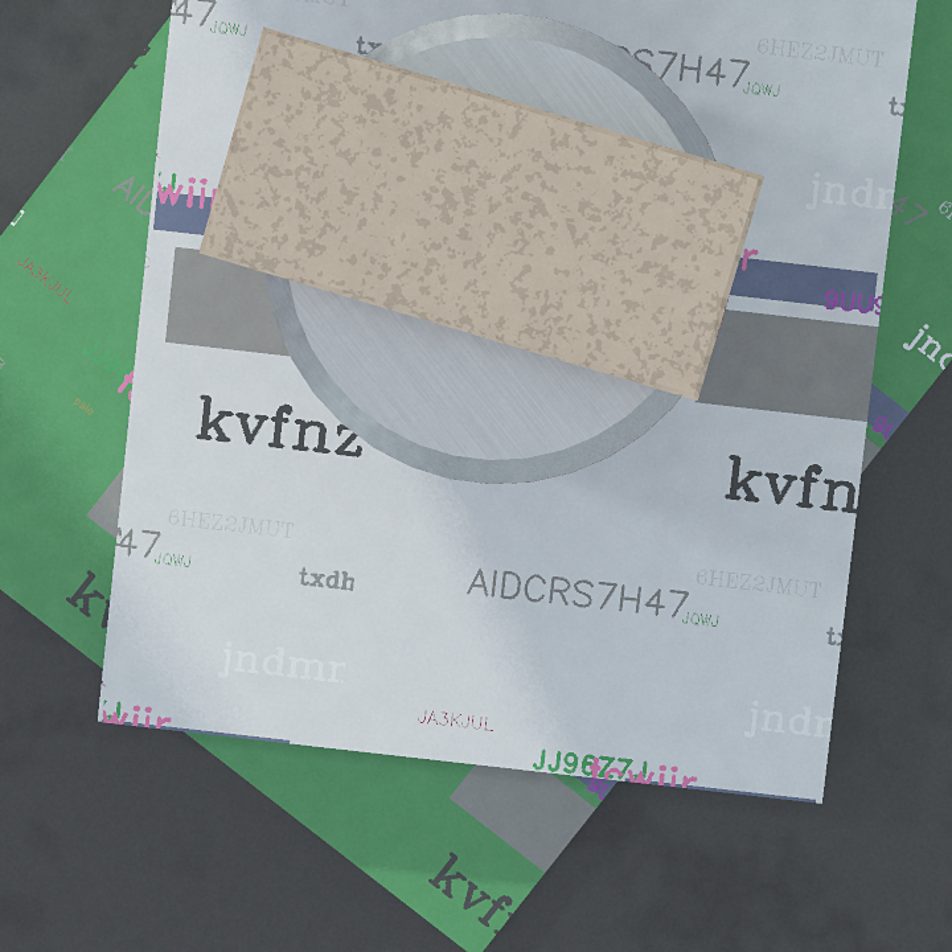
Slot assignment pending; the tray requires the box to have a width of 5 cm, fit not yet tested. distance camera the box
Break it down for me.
Actual size ≈ 3.4 cm
Edge pixels: (447, 325), (513, 102)
Size in the image = √((513 - 447)² + (325 - 102)²) = 233 px
Focal length ≈ 3180 px
Depth = focal length × actual size / size in the image = 3180 × 3.4 / 233 = 46.4 cm
